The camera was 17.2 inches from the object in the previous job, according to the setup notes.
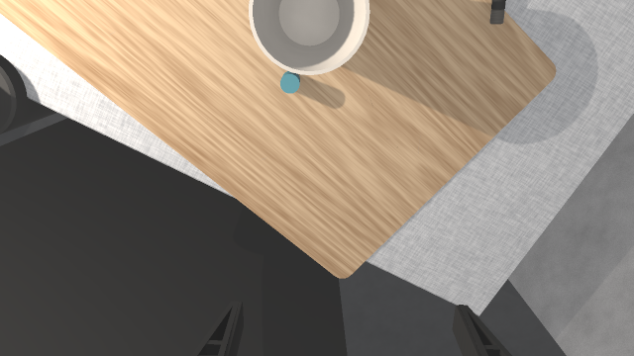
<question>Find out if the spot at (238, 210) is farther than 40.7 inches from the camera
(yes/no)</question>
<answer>Yes</answer>
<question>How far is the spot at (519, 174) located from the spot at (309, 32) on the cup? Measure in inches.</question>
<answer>They're about 10.7 inches apart.</answer>
